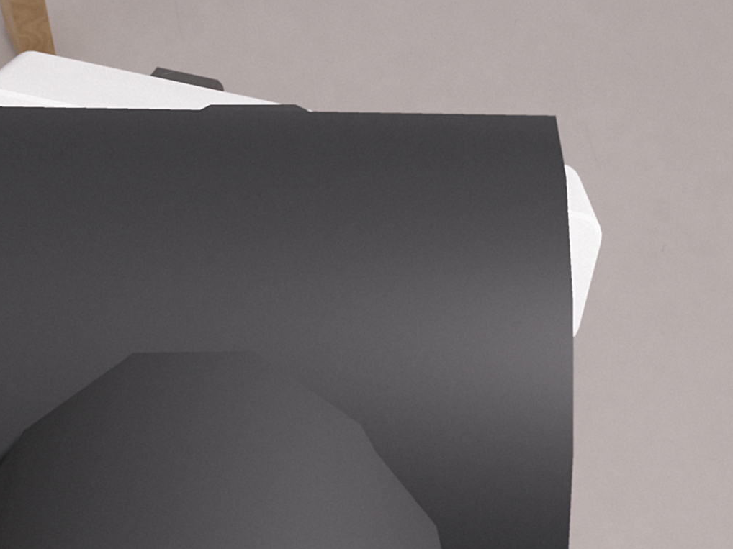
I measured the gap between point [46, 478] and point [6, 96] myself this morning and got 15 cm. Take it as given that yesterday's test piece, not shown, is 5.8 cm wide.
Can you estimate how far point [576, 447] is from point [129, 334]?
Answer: approximately 135.1 cm
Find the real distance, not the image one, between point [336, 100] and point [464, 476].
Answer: approximately 155.7 cm
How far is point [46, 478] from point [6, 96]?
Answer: 15 cm
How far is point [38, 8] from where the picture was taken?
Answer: approximately 170.5 cm
